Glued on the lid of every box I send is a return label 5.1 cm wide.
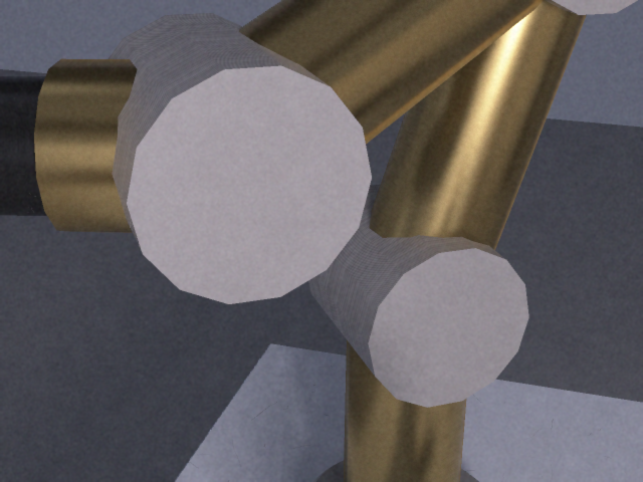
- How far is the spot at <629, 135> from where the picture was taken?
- around 465.4 cm
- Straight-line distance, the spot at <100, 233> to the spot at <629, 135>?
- around 251.5 cm
